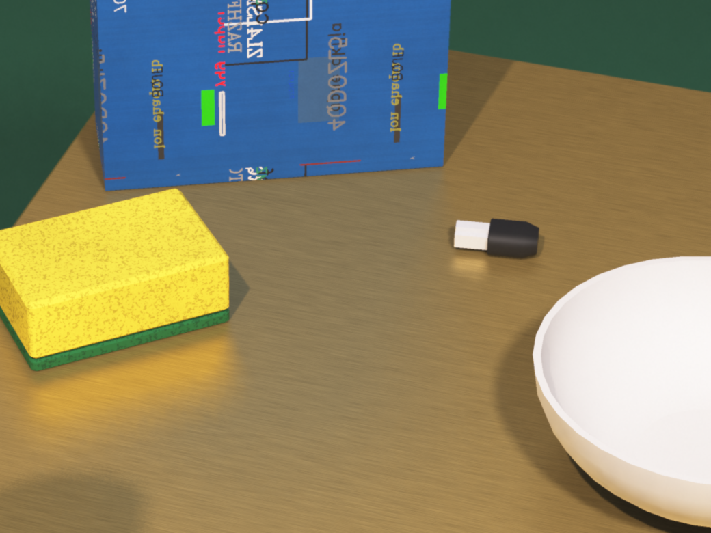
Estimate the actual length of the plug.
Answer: 37 mm
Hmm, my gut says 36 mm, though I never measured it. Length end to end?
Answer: 37 mm
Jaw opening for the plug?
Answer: 17 mm
